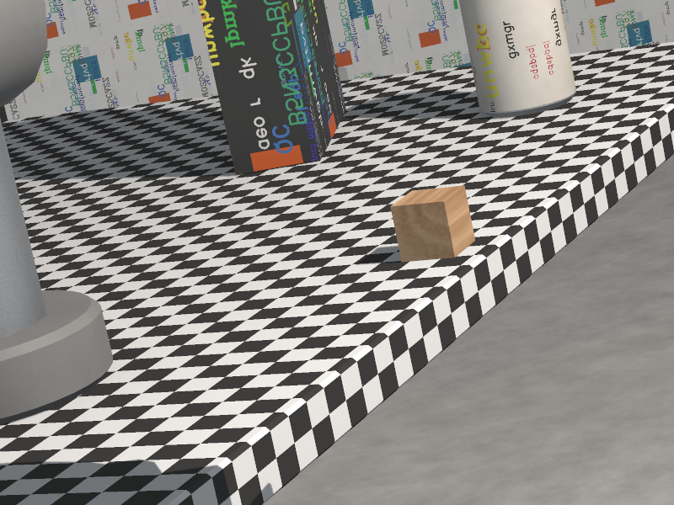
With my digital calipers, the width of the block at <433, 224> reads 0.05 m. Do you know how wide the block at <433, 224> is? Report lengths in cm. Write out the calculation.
True size ≈ 5.0 cm (from the question)
So the width is 5.0 cm.
